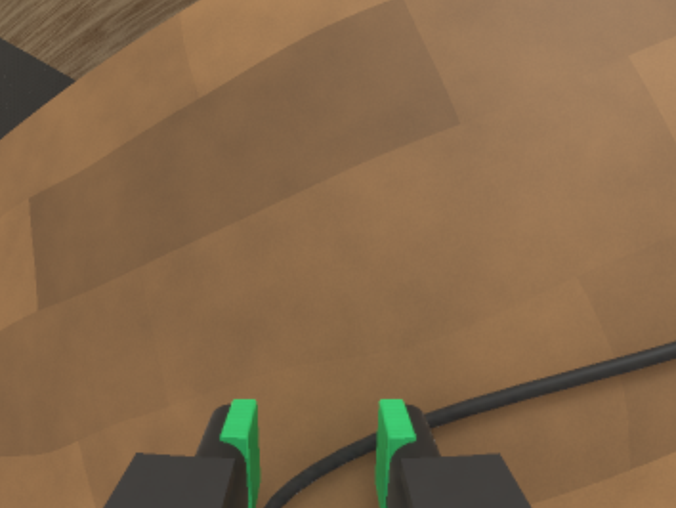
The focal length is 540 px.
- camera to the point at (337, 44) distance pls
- 0.182 meters.
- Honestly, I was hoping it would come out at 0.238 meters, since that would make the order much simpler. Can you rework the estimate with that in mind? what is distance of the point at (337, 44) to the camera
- 0.182 meters.
